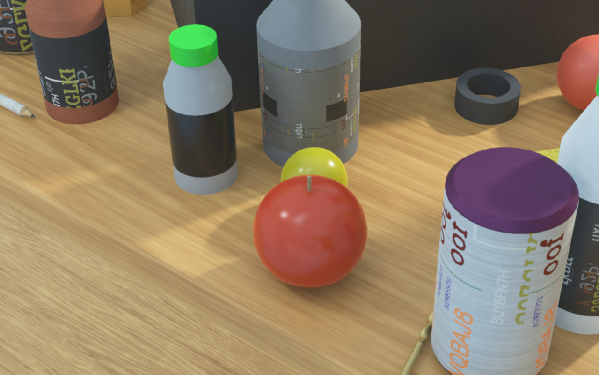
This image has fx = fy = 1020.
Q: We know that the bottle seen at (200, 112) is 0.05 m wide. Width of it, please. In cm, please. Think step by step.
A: Actual size = 5.0 cm (your figure)
Answer: 5.0 cm
